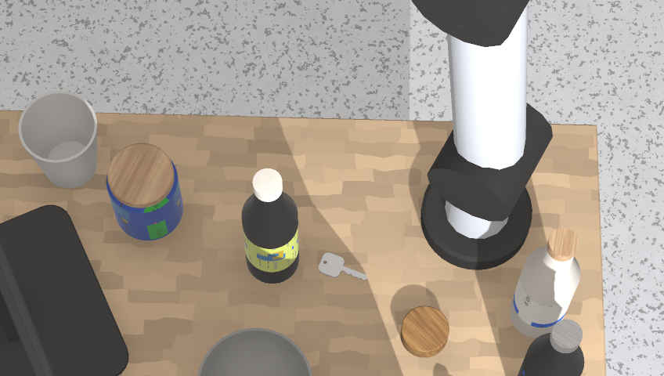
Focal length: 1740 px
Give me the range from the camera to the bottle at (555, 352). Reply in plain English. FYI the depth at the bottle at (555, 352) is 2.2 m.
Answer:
Measured from the camera, the bottle at (555, 352) is 2.2 m away.
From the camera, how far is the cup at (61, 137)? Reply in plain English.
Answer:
The distance from the camera to the cup at (61, 137) is 2.57 m.
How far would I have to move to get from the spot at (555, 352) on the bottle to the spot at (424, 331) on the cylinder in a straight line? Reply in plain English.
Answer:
The direct distance between the spot at (555, 352) on the bottle and the spot at (424, 331) on the cylinder works out to 0.29 m.
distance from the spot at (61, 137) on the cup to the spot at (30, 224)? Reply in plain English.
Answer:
Measured point to point, the spot at (61, 137) on the cup and the spot at (30, 224) are 0.14 m apart.
